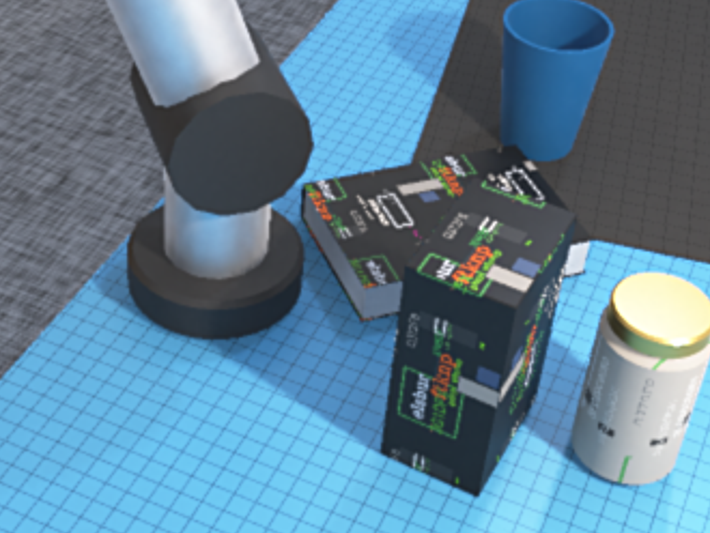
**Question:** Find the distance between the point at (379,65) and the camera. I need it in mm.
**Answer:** approximately 1194 millimeters

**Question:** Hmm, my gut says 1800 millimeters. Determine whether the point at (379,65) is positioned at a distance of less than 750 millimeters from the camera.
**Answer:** no

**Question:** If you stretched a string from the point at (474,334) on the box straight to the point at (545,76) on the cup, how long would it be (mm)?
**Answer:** approximately 334 millimeters

